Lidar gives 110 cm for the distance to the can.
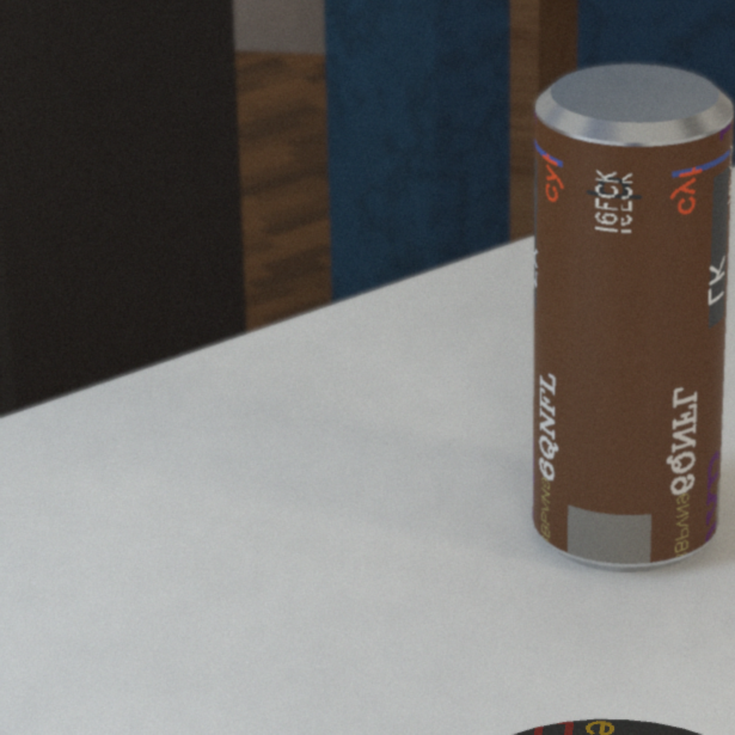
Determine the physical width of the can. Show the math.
Distance ≈ 110.0 cm (given)
Edges: (534, 317), (726, 319)
Apparent size = √((726 − 534)² + (319 − 317)²) = 192 px
Focal length ≈ 2890 px
Actual size = distance × apparent size ÷ focal length = 110.0 × 192 ÷ 2890 = 7.3 cm
